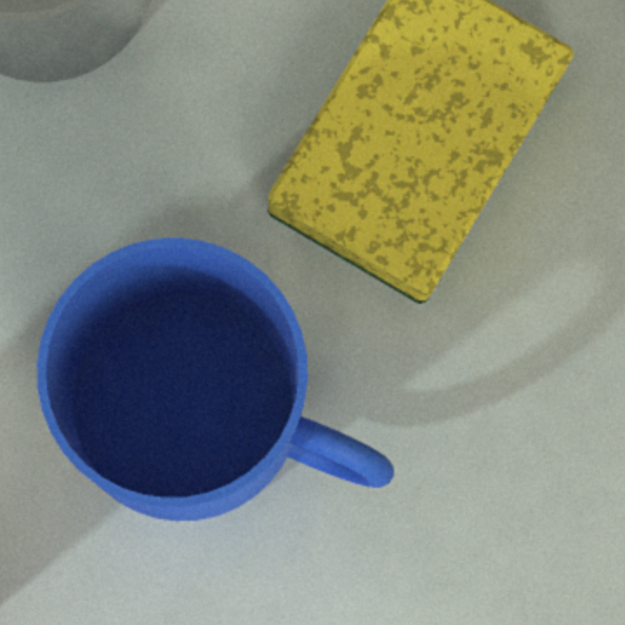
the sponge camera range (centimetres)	73.7
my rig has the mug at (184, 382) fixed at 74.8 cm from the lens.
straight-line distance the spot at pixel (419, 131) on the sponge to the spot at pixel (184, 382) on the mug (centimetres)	12.6
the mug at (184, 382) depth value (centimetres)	74.8
